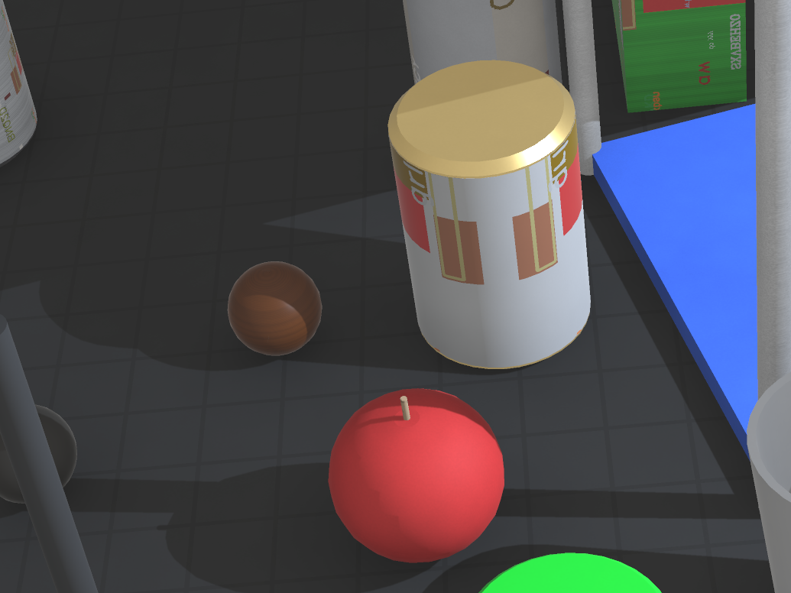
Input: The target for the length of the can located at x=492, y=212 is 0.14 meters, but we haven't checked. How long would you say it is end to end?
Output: 0.13 meters.
